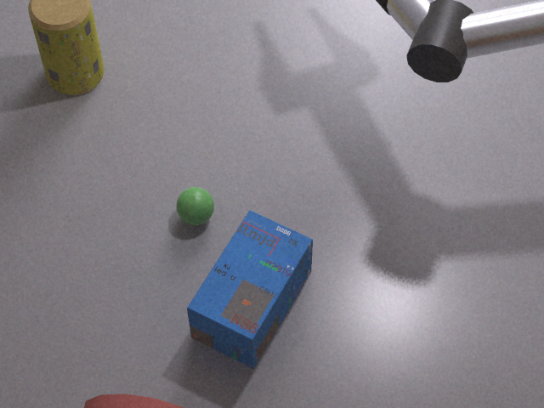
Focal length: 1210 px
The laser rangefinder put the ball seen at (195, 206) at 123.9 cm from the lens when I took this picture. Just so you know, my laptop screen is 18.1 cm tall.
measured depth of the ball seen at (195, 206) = 123.9 cm.
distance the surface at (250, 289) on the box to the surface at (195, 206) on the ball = 13 cm.
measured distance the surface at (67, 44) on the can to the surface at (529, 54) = 52.3 cm.
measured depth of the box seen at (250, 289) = 115.4 cm.
